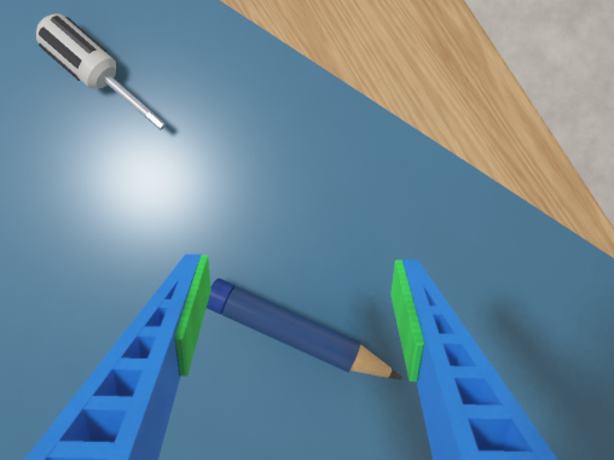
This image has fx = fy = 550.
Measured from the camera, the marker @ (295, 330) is 10.6 inches away.
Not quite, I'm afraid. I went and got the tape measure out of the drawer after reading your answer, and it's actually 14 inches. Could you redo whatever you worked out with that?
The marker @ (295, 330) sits 14 inches from the camera.
